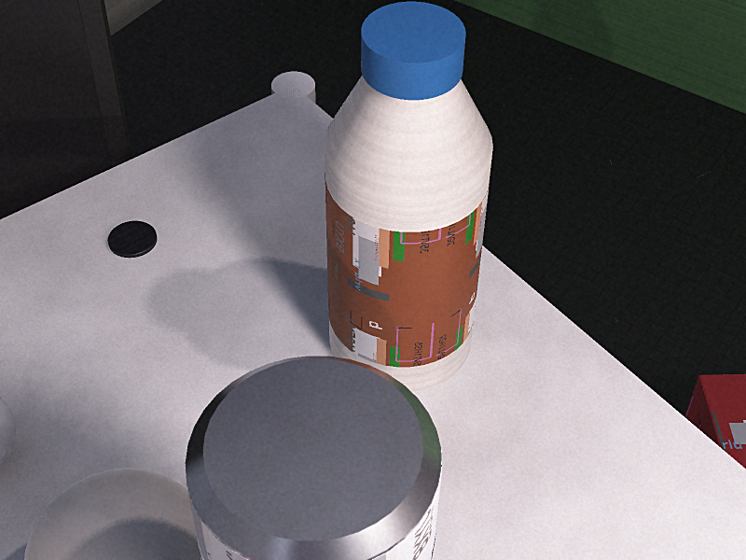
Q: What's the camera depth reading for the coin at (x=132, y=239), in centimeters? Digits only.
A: 46.4
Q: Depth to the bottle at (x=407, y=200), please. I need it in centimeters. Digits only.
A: 34.7
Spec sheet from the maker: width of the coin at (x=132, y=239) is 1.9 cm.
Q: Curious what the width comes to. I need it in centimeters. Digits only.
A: 1.9
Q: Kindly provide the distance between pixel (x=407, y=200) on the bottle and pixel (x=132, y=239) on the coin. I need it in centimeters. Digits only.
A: 15.9
